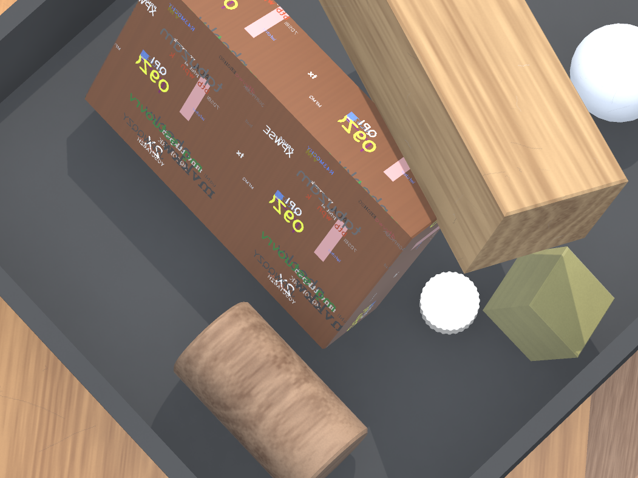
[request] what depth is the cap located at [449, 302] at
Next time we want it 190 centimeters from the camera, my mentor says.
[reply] 105.1 centimeters.
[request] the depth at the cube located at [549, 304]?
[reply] 101.2 centimeters.
